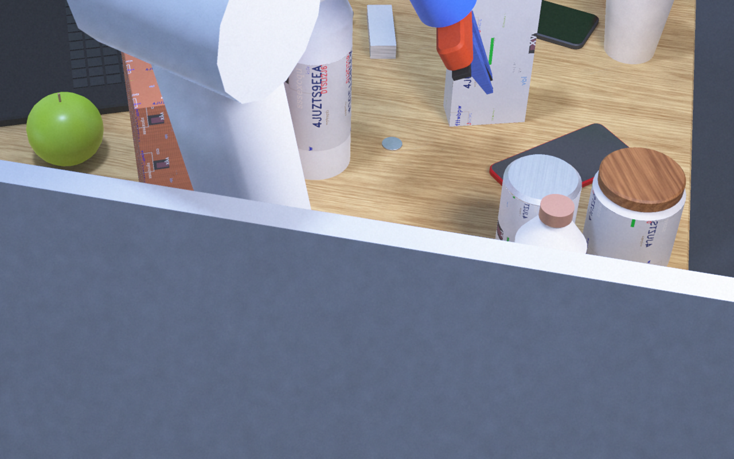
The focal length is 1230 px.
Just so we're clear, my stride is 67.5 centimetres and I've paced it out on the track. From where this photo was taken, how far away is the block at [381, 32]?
148.9 centimetres
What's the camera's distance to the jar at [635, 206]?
114.9 centimetres
